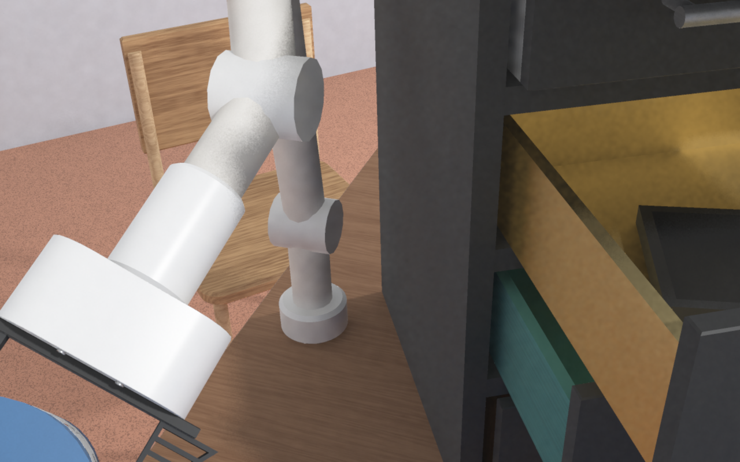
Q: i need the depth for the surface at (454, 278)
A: about 56.7cm
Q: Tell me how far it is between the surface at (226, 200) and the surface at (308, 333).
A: about 36.1cm
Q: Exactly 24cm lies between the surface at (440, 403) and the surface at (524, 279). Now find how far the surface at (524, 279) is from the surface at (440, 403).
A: 24cm
